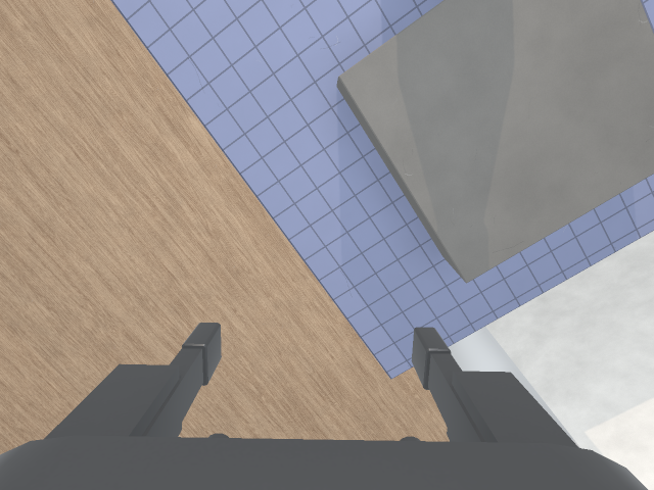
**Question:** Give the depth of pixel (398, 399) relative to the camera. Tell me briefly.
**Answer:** Looks like 148.9 cm.

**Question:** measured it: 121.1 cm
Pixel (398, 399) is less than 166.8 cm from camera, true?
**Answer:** Yep.

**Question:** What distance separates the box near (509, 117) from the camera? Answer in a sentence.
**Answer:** The depth is 21.5 cm.

